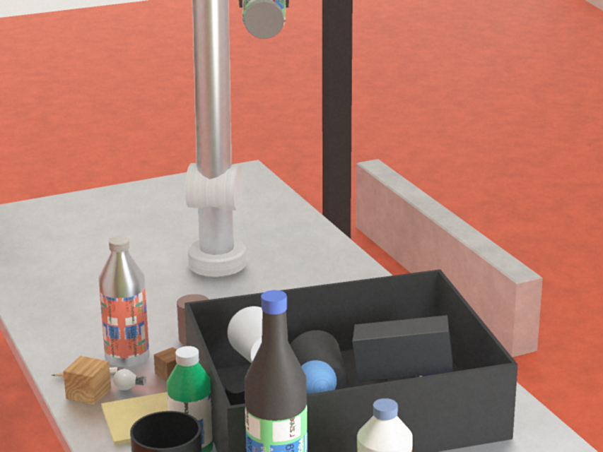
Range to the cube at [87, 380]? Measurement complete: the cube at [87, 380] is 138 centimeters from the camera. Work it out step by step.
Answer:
Depth ≈ 138.0 cm (given)
Answer: 138.0 cm
